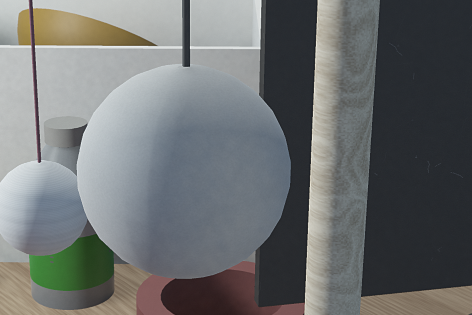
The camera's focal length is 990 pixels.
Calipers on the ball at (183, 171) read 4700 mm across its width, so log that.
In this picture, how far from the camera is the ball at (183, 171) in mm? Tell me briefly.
Around 277 mm.
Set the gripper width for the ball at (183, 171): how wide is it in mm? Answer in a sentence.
I think there's been a mix-up: it looks like 64 mm, not 4700 mm.
